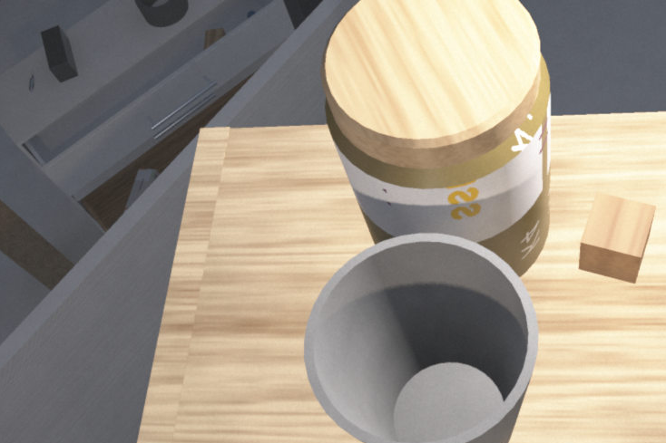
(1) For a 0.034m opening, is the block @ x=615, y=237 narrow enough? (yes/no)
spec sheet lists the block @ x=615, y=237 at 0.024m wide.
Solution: yes
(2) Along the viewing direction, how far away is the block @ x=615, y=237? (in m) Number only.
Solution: 0.321
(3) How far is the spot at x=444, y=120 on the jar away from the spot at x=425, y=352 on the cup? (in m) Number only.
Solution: 0.104
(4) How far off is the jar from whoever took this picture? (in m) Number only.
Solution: 0.248
